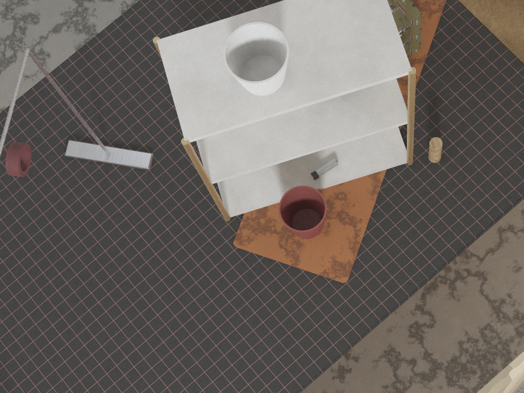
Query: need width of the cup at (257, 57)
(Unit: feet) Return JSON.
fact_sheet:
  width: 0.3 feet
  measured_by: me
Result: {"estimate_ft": 0.3}
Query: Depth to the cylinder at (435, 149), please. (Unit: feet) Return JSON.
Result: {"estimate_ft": 6.1}
